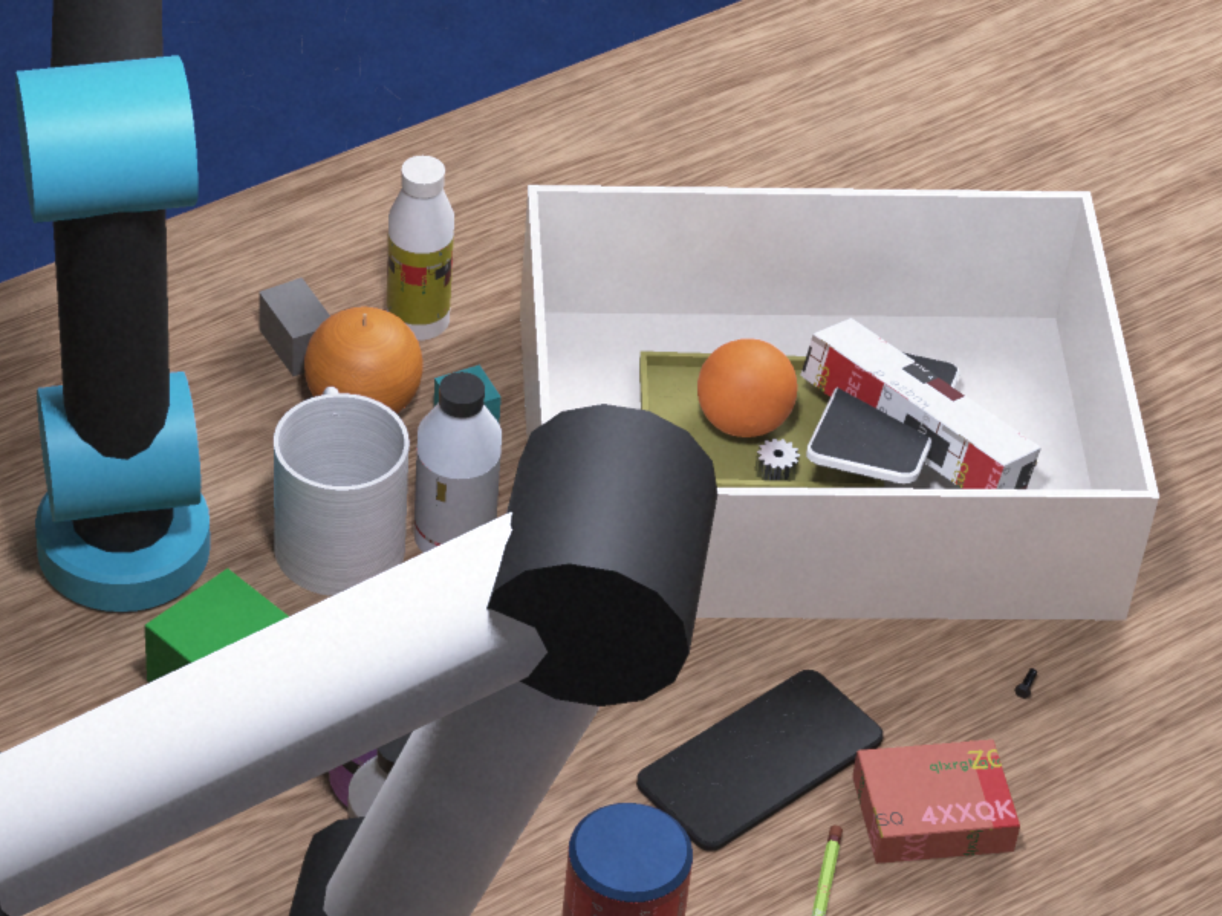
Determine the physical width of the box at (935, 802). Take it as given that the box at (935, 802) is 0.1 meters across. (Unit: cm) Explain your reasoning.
Actual size ≈ 10.0 cm (as stated)
No estimate is needed, so the answer is 10.0 cm.
